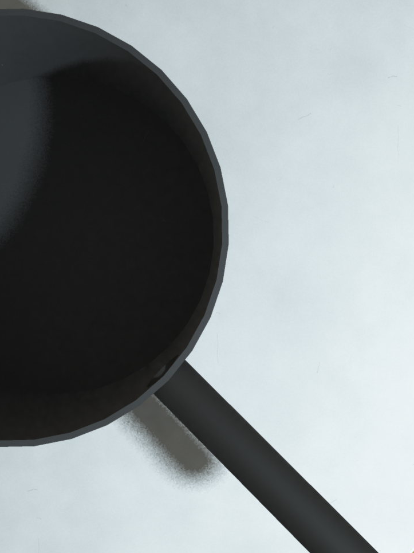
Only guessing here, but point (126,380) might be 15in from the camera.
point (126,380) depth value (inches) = 18.5
